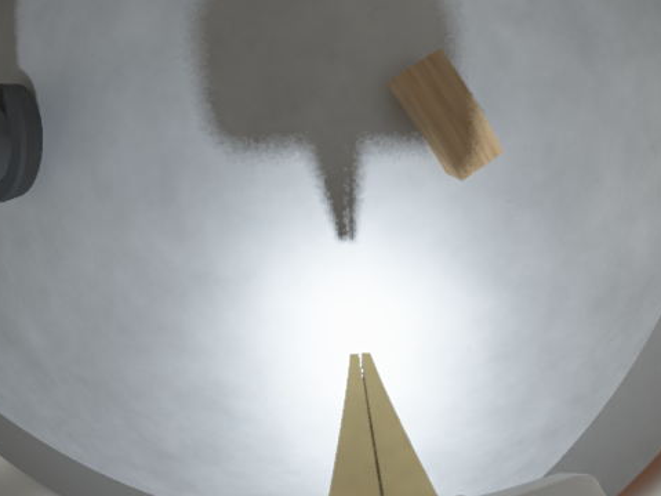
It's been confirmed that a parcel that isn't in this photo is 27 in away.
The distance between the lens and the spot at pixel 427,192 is 7.1 in.
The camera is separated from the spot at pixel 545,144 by 6.6 in.
